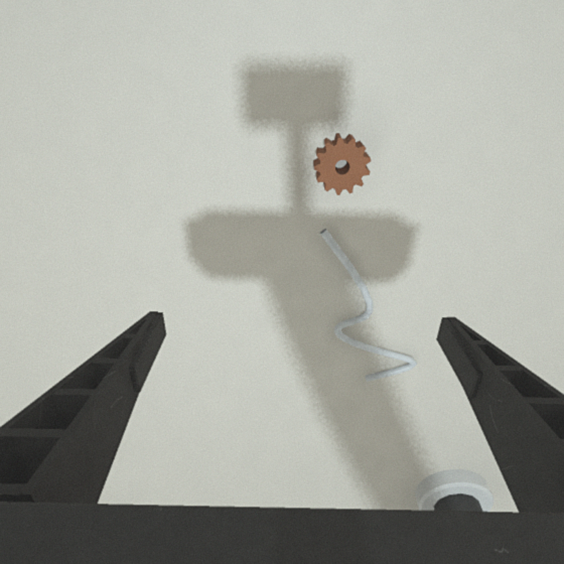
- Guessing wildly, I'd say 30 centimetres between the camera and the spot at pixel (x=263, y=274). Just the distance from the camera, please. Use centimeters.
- It's 34.9 cm away.
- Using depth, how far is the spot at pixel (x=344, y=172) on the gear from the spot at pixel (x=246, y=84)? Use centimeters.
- I get 9.4 cm.
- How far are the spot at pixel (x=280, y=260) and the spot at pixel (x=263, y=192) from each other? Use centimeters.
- Just about 6.2 cm.
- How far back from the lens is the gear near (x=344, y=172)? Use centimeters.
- Its depth is about 28.3 cm.
